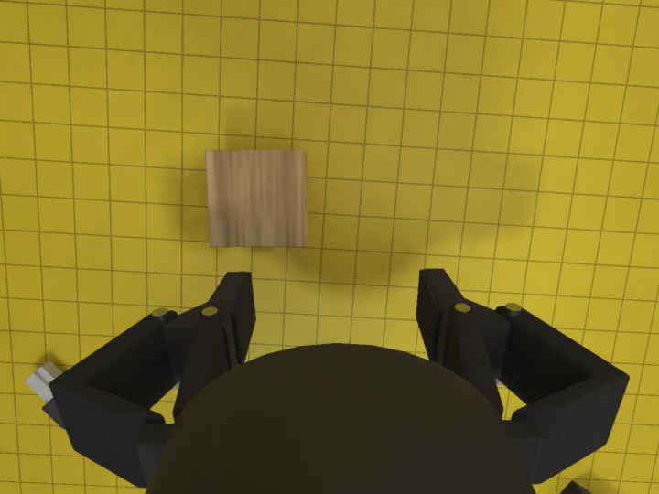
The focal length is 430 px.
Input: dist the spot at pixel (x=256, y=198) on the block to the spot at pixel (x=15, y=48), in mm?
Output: 132 mm.
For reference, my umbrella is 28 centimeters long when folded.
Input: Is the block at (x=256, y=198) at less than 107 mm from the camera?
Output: No.
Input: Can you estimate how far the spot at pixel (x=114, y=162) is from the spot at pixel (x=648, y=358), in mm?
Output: 278 mm.
